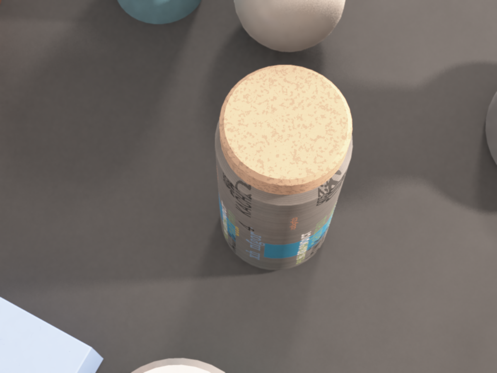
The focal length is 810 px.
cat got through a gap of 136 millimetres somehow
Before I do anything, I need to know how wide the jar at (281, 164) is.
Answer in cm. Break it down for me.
Depth ≈ 36.0 cm
Opposite edges: (216, 167), (347, 167)
Span in the image = 347 - 216 = 131 px
Physical span = depth × span in the image / focal length = 36.0 × 131 / 810 = 5.8 cm
